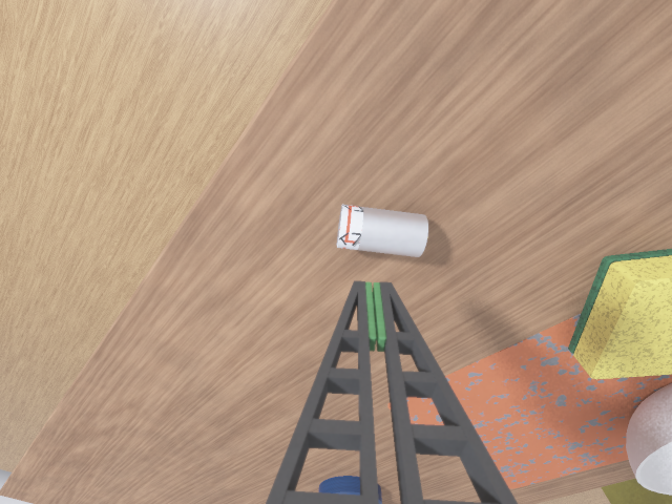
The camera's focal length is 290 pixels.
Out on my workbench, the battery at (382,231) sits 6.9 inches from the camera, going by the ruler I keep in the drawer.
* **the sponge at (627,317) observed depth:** 7.8 inches.
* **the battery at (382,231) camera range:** 6.9 inches.
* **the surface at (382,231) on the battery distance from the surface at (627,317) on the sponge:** 7.2 inches.
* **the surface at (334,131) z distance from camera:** 6.7 inches.
